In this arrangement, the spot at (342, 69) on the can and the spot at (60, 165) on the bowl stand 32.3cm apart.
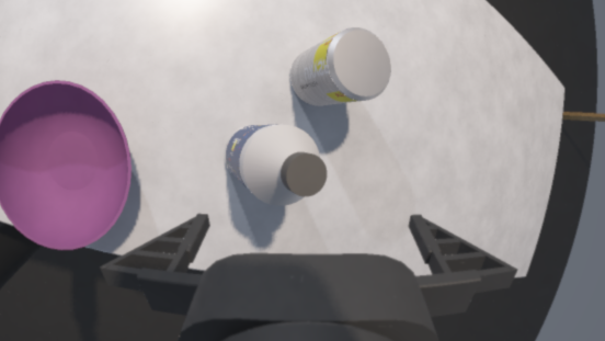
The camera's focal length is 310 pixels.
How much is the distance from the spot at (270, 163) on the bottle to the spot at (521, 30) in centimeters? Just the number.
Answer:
262.3
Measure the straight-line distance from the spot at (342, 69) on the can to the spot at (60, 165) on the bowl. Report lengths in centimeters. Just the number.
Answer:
32.3
